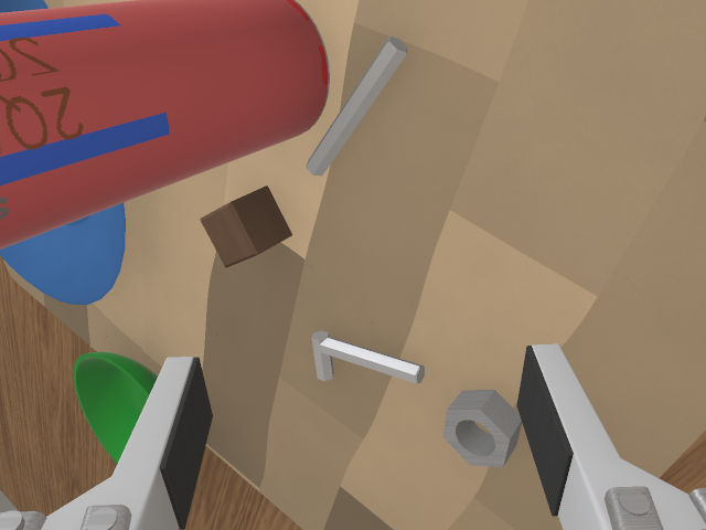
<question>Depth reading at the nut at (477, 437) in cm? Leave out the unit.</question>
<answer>23.6</answer>
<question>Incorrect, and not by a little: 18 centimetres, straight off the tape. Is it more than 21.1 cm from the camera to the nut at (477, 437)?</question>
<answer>no</answer>
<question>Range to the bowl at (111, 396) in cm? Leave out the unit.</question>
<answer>31.8</answer>
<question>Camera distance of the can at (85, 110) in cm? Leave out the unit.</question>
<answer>10.6</answer>
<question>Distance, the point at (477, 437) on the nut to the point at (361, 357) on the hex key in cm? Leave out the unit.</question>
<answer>4.4</answer>
